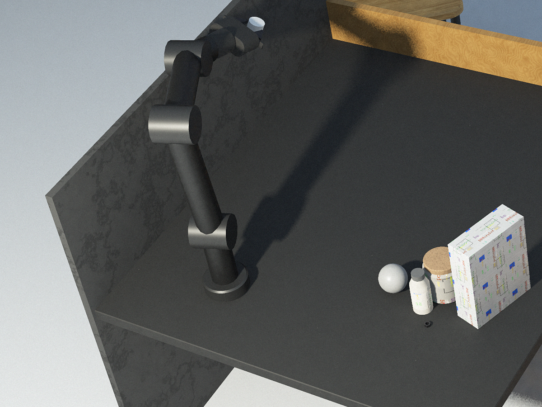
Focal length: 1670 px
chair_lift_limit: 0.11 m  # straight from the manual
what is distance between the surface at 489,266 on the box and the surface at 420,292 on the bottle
About 0.18 m.
